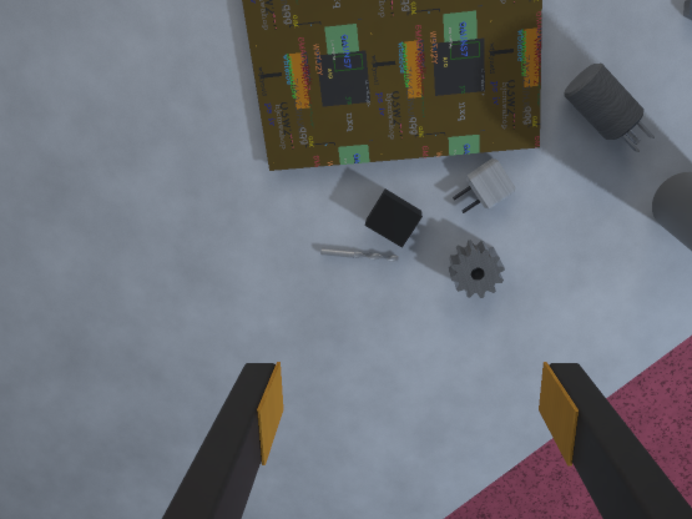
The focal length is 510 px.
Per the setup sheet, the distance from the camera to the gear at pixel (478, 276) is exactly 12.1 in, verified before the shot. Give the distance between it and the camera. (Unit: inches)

12.1

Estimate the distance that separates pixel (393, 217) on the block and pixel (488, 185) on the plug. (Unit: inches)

2.3

